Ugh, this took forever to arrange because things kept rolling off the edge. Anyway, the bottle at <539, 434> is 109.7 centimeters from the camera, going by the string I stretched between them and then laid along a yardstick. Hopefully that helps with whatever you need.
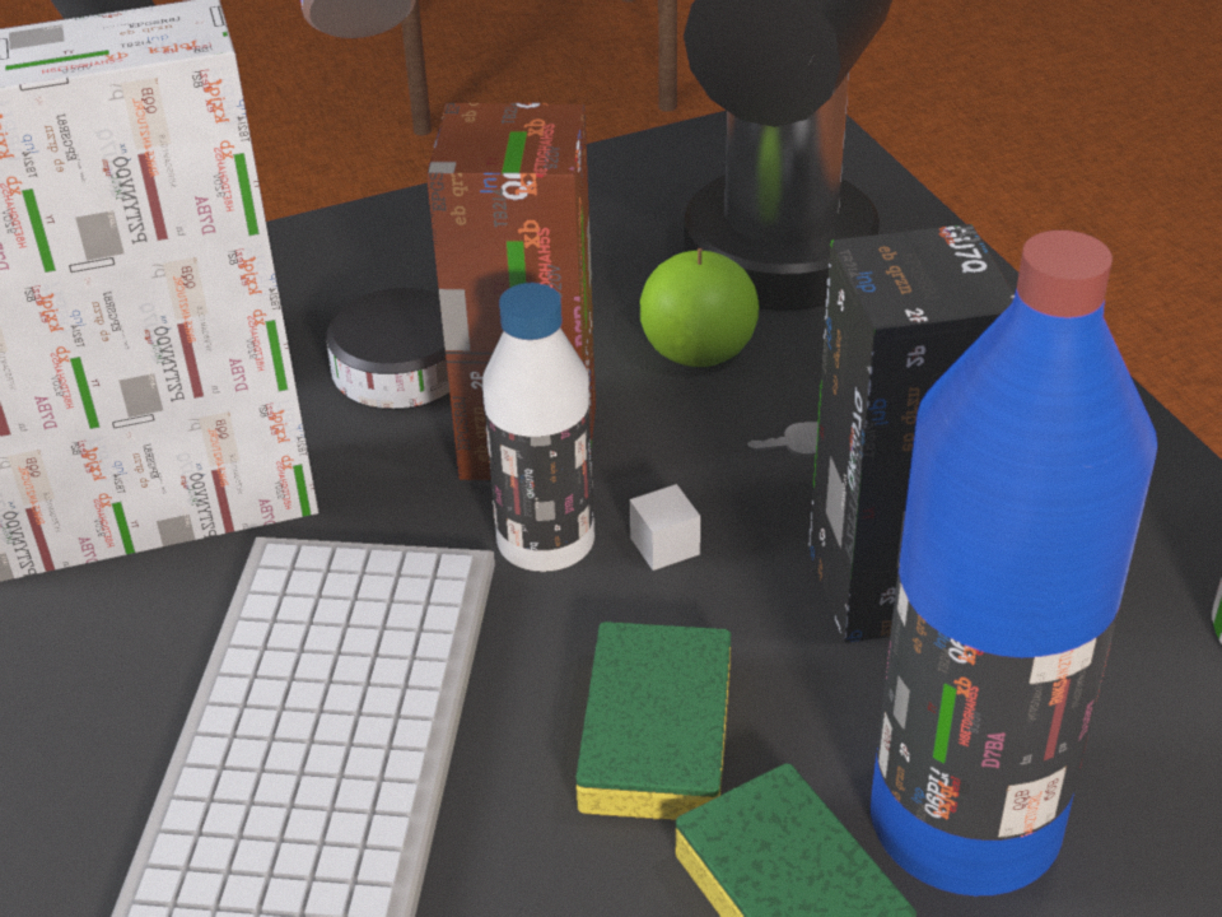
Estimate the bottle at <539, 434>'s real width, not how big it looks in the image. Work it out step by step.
Distance from the camera ≈ 109.7 cm (your figure)
Opposite edges: (486, 429), (588, 424)
Span in the image = √((588 − 486)² + (429 − 424)²) = 102 px
Focal length ≈ 1720 px
Actual span = distance from the camera × span in the image ÷ focal length = 109.7 × 102 ÷ 1720 = 6.5 cm
